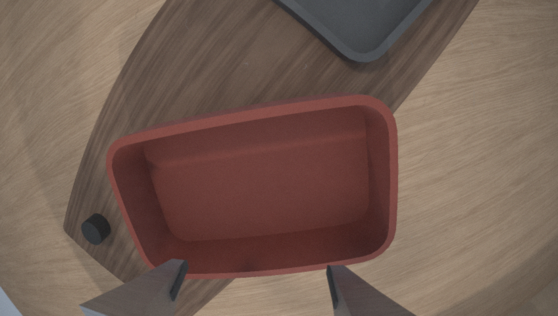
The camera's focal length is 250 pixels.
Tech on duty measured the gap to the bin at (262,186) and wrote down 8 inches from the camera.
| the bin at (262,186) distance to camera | 8 inches. |
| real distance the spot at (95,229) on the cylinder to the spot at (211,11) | 9.1 inches. |
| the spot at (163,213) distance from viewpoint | 8.4 inches. |
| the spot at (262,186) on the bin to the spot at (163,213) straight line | 3.9 inches. |
